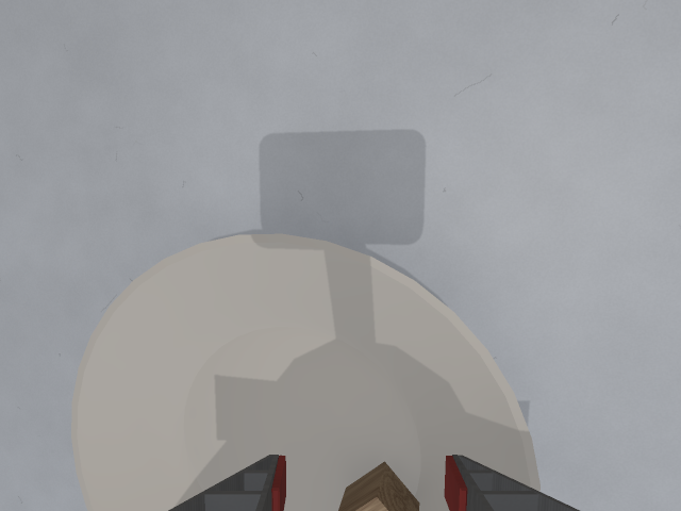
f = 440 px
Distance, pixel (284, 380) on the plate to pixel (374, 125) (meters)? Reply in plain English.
Roughly 0.109 meters.
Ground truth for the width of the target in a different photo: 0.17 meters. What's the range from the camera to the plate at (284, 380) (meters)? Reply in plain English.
Around 0.186 meters.
